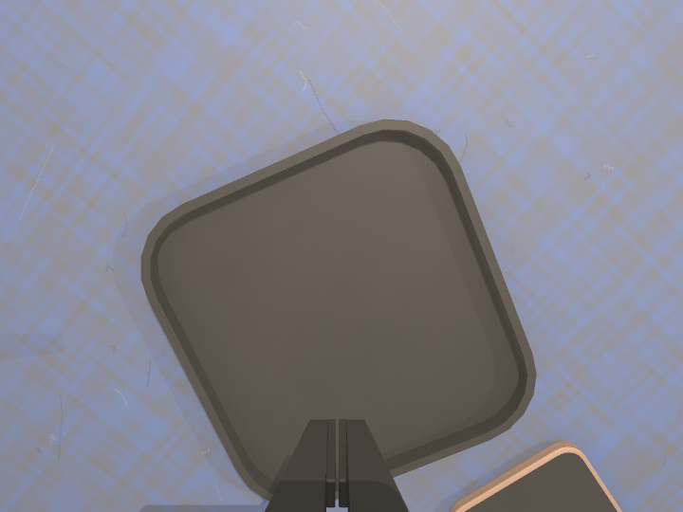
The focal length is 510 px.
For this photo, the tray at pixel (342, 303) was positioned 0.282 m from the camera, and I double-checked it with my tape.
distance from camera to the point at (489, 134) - 0.269 m
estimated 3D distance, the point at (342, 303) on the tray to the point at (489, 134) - 0.12 m
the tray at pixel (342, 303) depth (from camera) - 0.282 m
